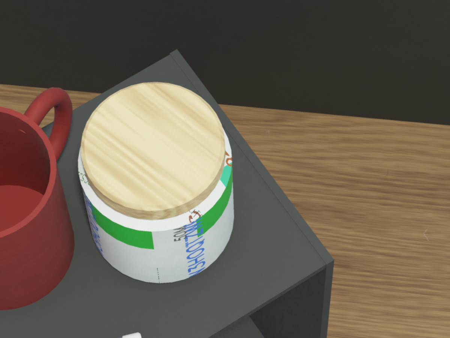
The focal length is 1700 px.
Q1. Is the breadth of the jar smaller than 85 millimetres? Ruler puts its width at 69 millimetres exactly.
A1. yes

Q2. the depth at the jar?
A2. around 756 millimetres

